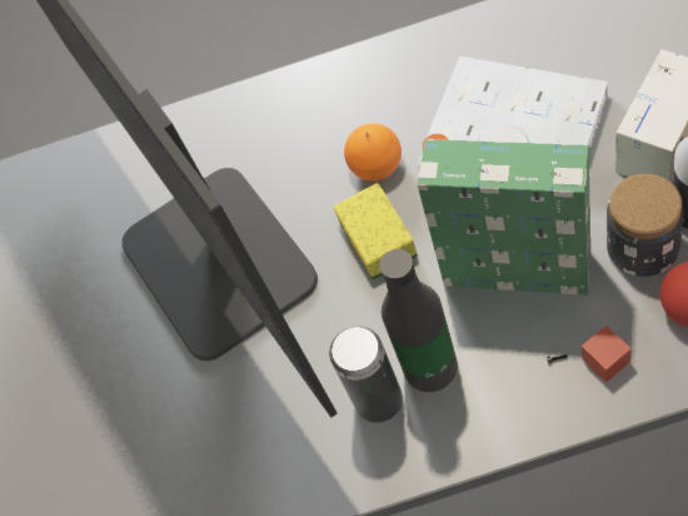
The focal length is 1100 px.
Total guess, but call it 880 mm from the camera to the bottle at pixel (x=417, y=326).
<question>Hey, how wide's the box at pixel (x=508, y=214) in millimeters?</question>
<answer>162</answer>
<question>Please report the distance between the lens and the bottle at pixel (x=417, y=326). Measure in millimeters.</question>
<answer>1046</answer>
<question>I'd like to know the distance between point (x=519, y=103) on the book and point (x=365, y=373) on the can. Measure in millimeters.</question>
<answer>424</answer>
